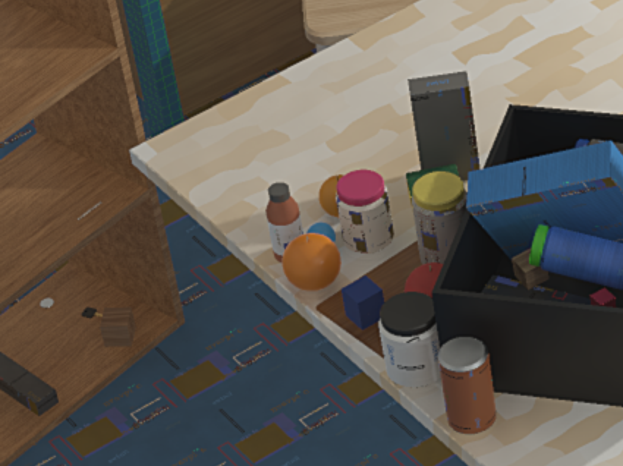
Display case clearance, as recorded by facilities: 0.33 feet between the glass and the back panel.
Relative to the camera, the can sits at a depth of 13.5 feet.
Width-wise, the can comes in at 0.2 feet.
